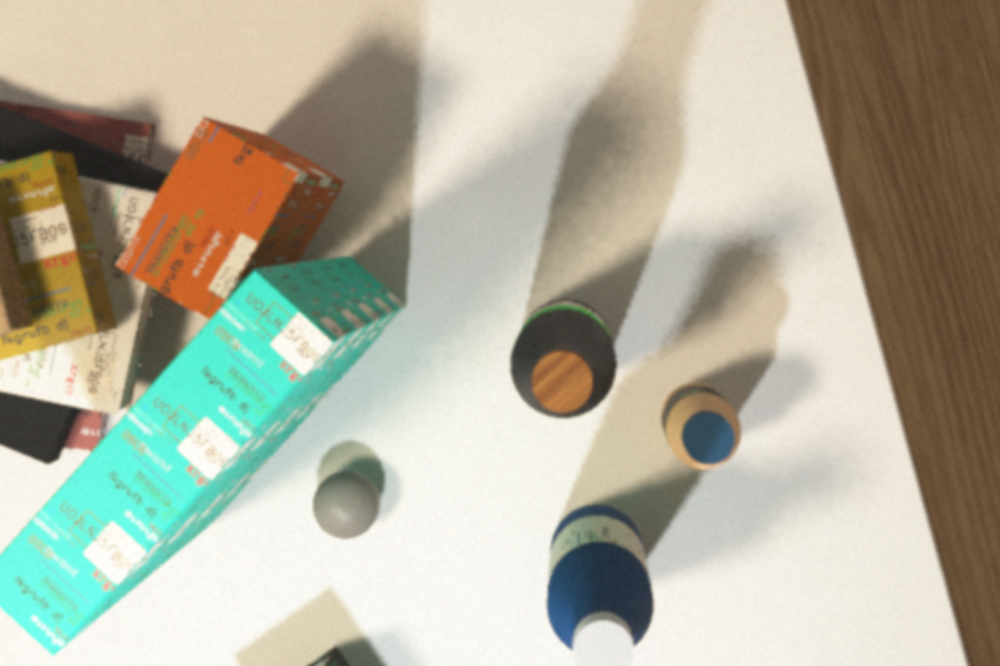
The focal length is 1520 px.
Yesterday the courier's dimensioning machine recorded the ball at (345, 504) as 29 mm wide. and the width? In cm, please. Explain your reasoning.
Physical span = 2.9 cm (given)
So the width is 2.9 cm.
